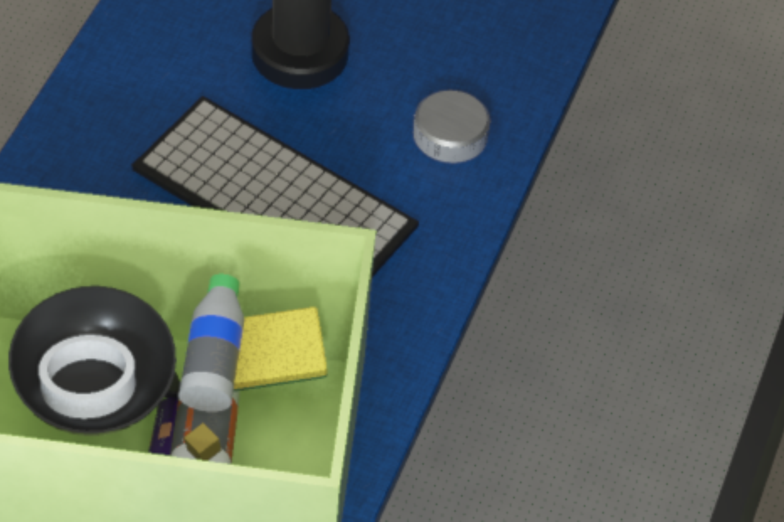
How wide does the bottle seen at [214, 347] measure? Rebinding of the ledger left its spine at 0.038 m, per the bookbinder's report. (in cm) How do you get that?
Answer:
Depth ~ 232.6 cm
Edges: (188, 338), (240, 346)
Size in the image = sqrt((240 - 188)**2 + (346 - 338)**2) = 53 px
Focal length ~ 2420 px
Real size = depth * size in the image / focal length = 232.6 * 53 / 2420 = 5.1 cm
